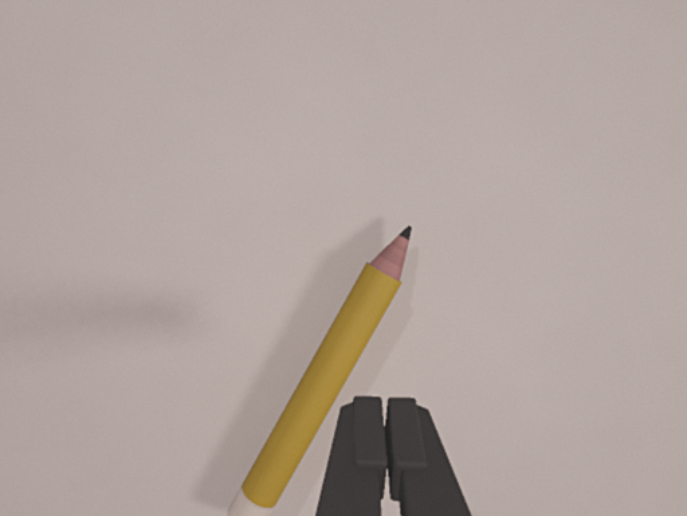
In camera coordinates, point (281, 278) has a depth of 13.6 centimeters.
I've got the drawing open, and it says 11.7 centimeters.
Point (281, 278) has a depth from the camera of 11.7 centimeters.
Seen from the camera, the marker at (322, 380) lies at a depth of 11.1 centimeters.
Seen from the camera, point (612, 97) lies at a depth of 11.8 centimeters.
